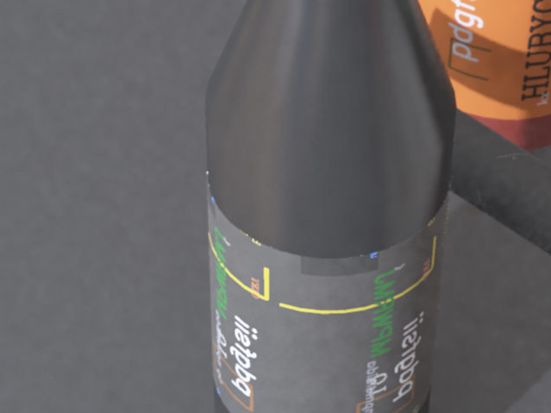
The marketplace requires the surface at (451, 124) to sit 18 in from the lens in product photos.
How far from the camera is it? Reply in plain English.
I'd estimate 18.3 in.
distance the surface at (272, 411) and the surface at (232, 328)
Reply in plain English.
1 in
